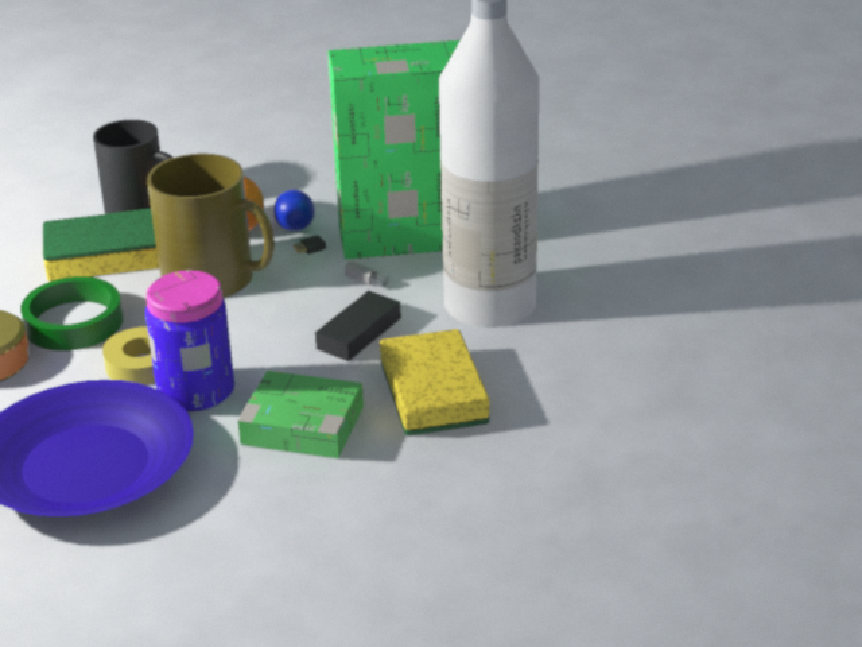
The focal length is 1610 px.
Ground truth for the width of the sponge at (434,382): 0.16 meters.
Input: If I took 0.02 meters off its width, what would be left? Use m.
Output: 0.14 meters
